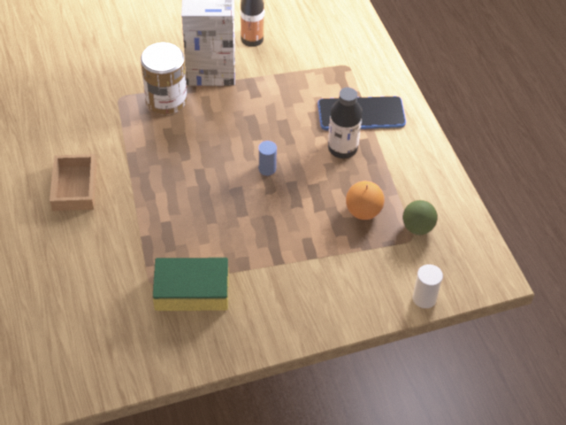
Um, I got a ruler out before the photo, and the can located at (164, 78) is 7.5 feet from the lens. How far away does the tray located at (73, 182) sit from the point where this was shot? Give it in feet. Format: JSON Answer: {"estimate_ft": 7.4}
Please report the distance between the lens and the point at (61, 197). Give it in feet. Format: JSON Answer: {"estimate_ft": 7.2}
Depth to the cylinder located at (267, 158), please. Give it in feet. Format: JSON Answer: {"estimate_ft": 7.3}
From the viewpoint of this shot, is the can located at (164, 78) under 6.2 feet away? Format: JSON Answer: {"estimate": false}
